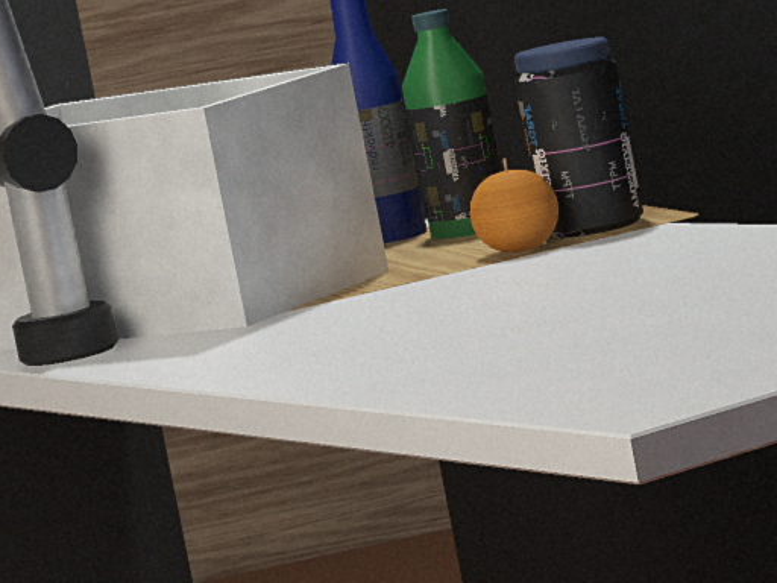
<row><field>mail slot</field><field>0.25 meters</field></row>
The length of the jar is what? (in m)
~0.15 meters
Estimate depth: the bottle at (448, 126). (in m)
~3.31 meters
